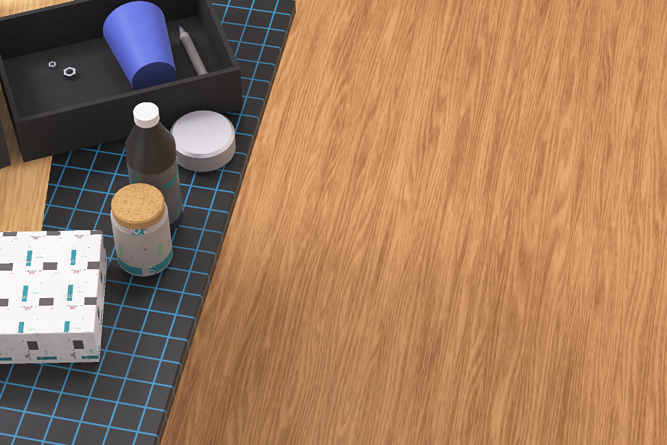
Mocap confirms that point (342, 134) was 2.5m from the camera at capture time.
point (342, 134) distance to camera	2.5m
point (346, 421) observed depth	2.2m
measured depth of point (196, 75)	1.8m
